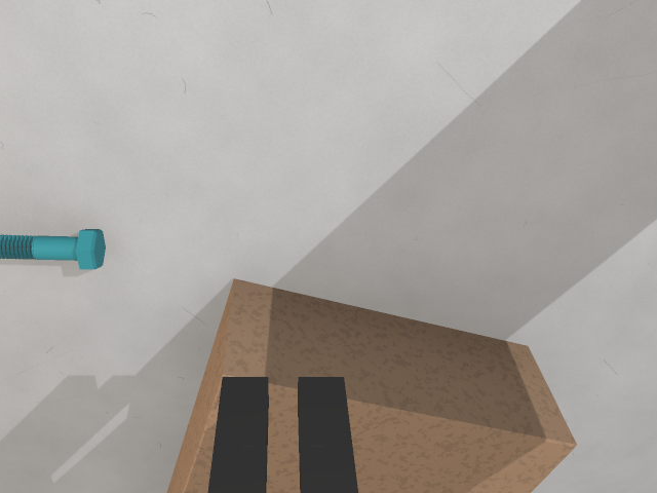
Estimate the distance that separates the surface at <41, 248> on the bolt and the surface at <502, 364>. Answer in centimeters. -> They're about 20.3cm apart.
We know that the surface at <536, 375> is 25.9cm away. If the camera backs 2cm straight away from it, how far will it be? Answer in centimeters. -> That would be 27.9cm.
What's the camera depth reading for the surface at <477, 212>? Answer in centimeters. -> 23.1cm from the camera.
